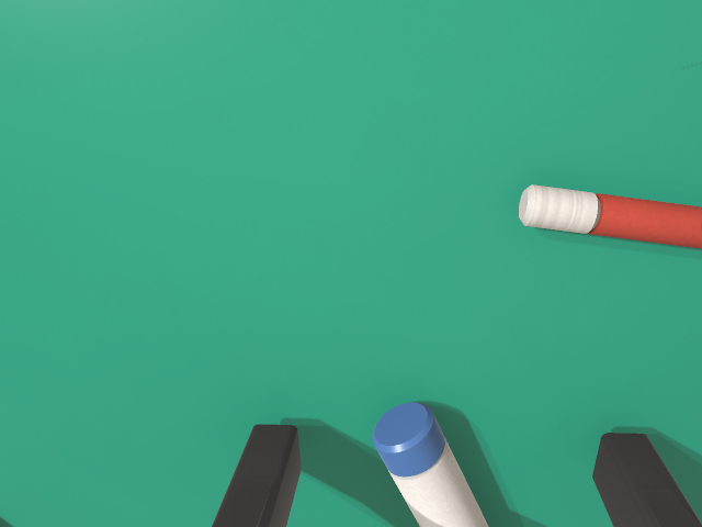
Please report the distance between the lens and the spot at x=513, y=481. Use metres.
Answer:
approximately 0.117 m
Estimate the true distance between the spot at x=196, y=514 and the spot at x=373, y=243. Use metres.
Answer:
approximately 0.091 m
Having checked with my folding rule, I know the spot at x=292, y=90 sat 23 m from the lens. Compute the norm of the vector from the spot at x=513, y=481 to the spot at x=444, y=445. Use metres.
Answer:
approximately 0.028 m
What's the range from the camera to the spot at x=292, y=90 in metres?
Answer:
That 23 m doesn't fit this picture. I'd estimate 0.088 m.
